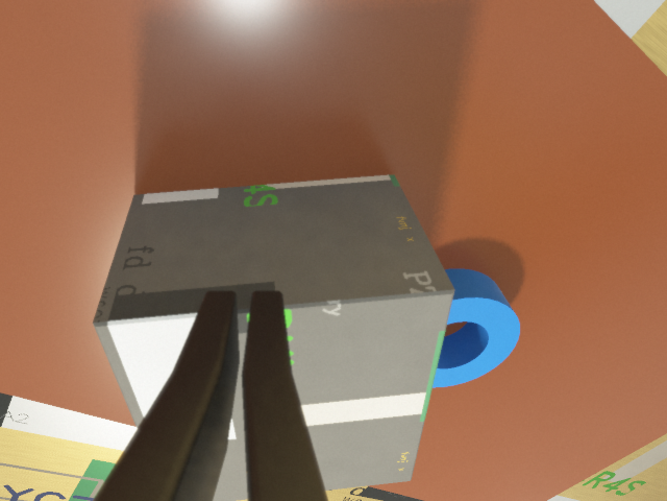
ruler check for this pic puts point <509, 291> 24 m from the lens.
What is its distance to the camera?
It looks closer to 23.6 cm, so I'd double-check that 24 m.
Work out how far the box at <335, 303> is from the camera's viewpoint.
approx. 13 cm
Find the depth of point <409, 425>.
approx. 17.2 cm
